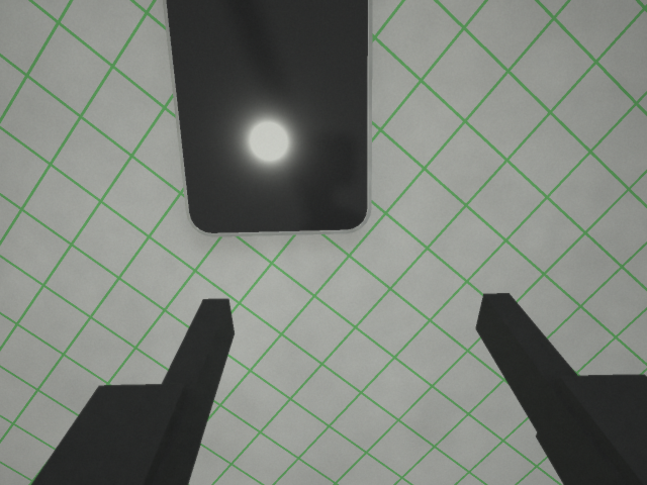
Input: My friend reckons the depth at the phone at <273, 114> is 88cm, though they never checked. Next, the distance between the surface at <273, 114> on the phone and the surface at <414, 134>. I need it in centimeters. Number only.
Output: 5.9
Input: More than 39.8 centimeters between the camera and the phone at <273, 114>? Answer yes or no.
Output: No
